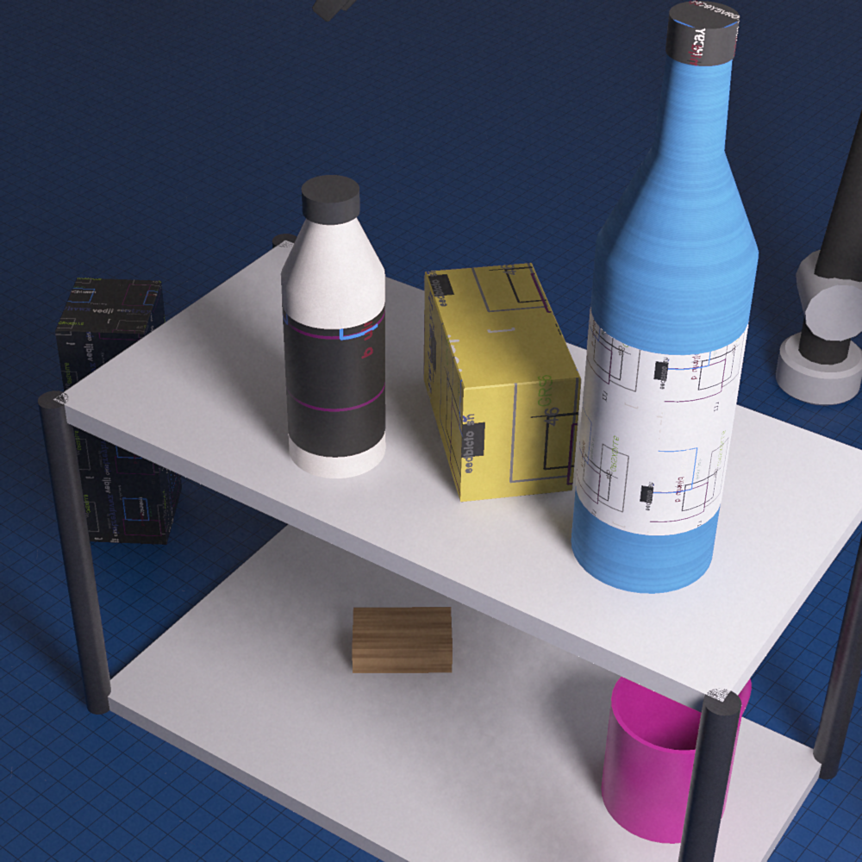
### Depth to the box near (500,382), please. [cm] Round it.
~88 cm

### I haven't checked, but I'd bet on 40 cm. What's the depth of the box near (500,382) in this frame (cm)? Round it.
~88 cm

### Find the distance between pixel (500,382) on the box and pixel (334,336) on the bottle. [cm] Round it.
~9 cm

